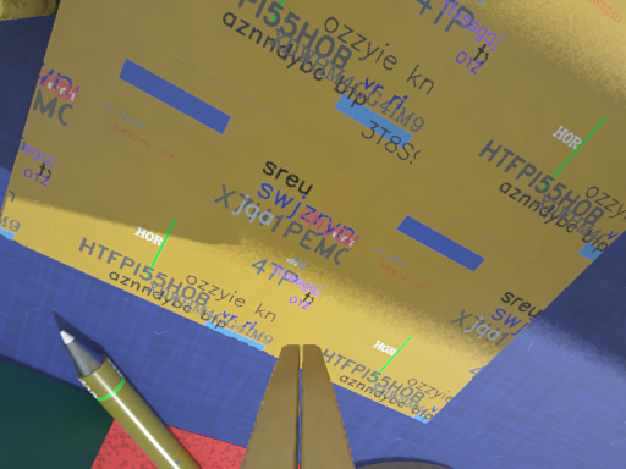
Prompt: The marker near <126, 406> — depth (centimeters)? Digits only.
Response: 17.4

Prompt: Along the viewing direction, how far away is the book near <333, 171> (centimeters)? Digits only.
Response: 11.2

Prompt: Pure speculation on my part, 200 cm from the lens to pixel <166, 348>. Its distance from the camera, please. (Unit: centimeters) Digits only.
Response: 17.5

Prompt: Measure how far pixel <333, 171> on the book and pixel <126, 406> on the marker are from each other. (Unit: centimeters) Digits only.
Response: 12.6

